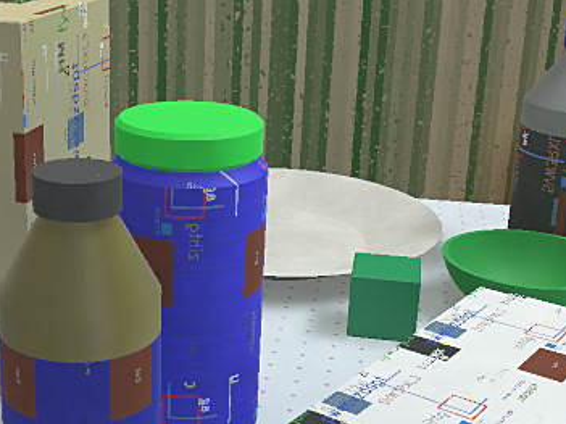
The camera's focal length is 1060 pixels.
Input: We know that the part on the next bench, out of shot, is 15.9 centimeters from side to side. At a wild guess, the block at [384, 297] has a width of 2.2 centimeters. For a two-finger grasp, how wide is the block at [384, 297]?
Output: Approximately 3.4 centimeters.
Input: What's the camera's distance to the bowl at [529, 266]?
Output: Approximately 61.5 centimeters.
